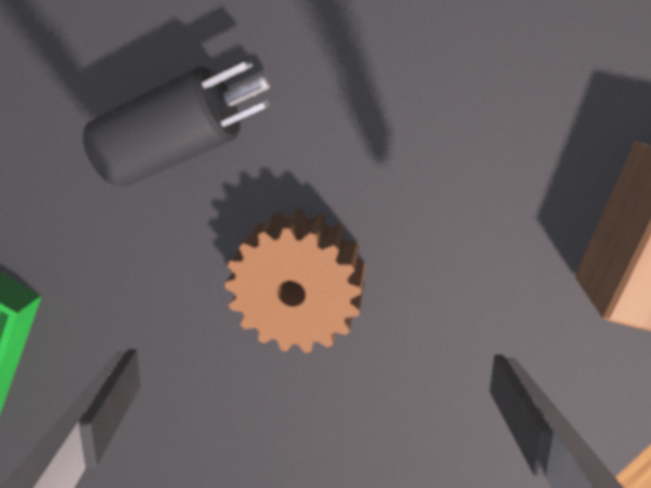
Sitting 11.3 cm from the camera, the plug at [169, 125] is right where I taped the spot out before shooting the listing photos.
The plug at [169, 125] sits 11.3 cm from the camera.
